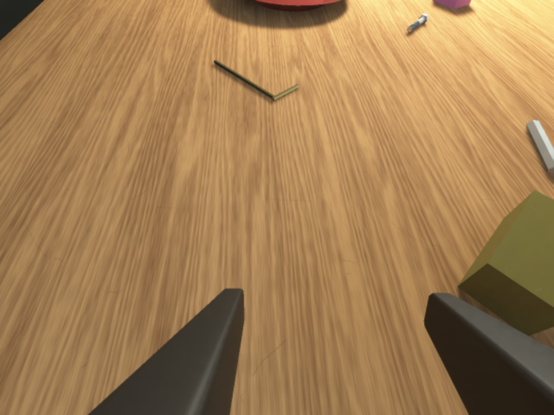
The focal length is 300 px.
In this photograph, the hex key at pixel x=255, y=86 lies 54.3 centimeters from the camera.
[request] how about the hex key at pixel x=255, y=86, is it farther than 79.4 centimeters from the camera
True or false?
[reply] False
